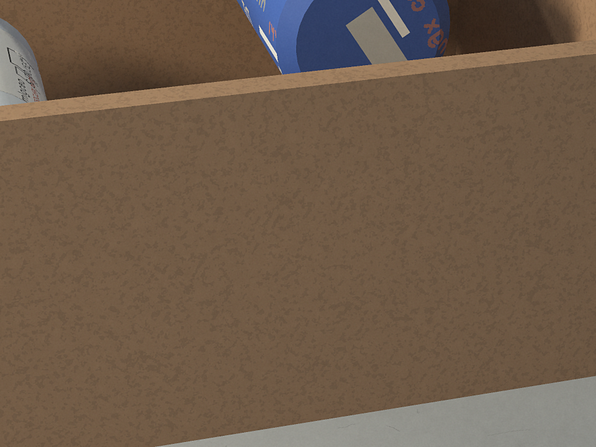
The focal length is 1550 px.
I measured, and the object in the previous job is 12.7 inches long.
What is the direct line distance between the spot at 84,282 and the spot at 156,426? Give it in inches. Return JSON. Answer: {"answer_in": 2.3}
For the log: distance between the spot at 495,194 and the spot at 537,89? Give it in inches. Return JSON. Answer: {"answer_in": 1.4}
